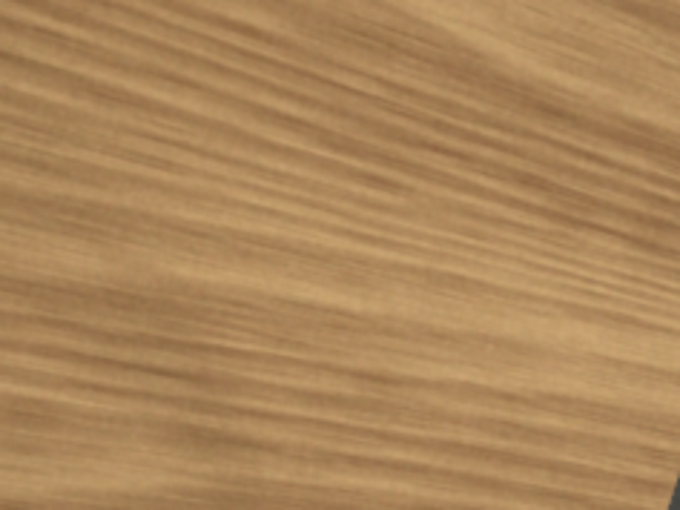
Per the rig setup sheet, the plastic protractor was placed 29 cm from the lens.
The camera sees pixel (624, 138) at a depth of 14 cm.
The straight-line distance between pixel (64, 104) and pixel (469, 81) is 5 cm.
